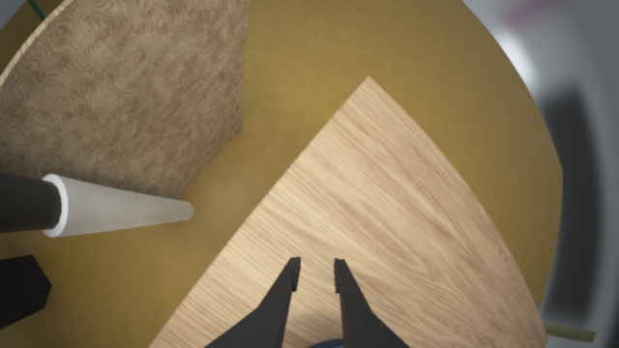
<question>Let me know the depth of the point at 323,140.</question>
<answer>About 307 millimeters</answer>
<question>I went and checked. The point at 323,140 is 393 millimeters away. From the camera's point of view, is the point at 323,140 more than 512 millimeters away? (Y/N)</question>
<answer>N</answer>
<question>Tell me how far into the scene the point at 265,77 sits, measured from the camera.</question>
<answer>About 1515 millimeters</answer>
